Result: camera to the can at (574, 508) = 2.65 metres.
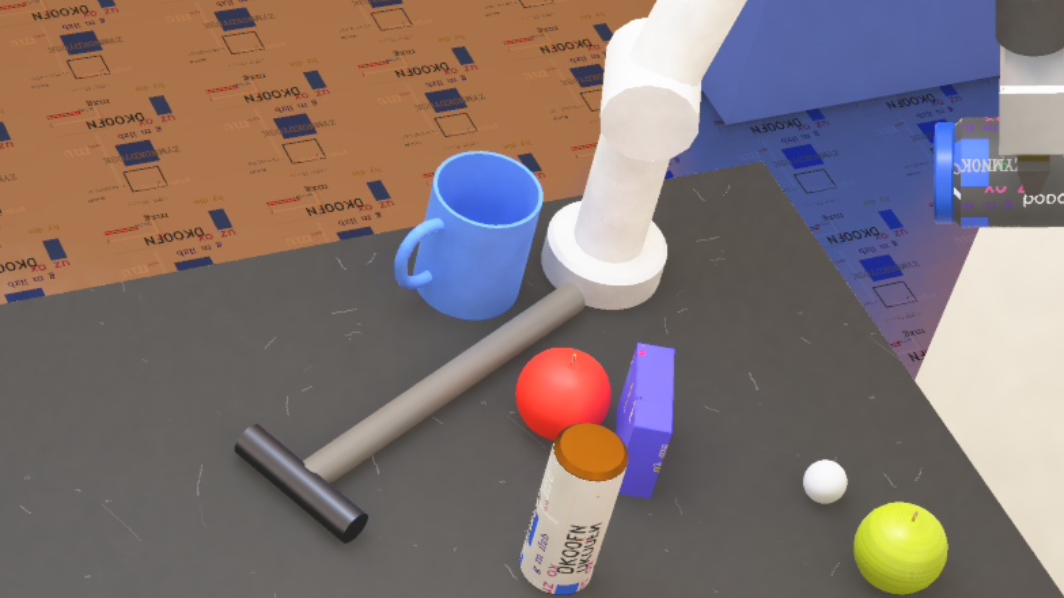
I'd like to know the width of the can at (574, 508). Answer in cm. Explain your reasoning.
Depth = 265.0 cm (from the question)
Edge pixels: (538, 498), (607, 520)
Size in pixels = sqrt((607 - 538)^2 + (520 - 498)^2) = 72 px
Focal length ≈ 2830 px
Real size = depth * size in pixels / focal length = 265.0 * 72 / 2830 = 6.7 cm
